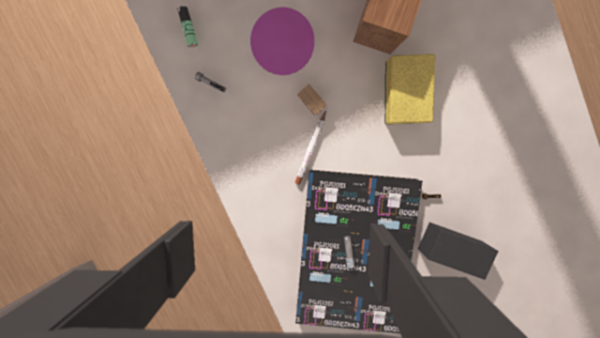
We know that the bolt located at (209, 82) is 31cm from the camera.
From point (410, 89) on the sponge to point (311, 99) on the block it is 10.1cm.
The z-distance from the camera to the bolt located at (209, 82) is 31cm.
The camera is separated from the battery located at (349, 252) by 31.6cm.
